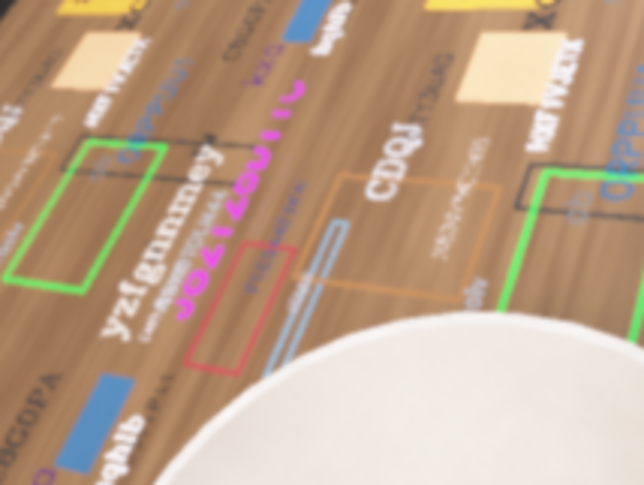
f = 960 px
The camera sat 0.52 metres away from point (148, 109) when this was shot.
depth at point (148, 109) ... 0.52 metres
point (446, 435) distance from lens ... 0.32 metres
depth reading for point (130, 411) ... 0.4 metres
